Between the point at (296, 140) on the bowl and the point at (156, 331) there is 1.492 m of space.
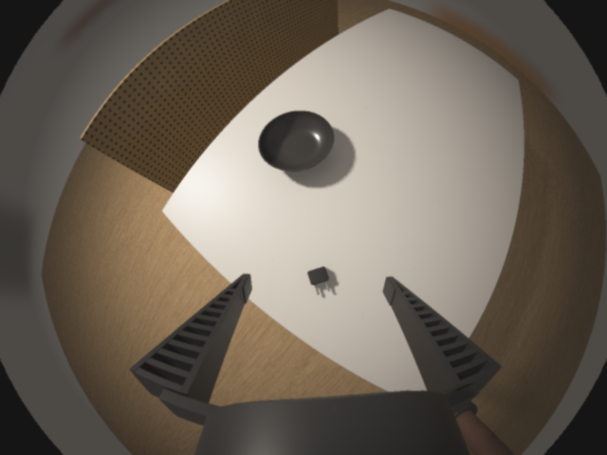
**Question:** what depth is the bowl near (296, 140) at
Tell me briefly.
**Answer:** Depth: 0.341 m.

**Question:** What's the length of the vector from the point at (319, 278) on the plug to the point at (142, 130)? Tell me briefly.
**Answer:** Straight line: 0.59 m.

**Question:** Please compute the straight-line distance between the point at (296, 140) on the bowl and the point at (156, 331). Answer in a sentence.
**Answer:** No need to estimate: it's 1.492 m.

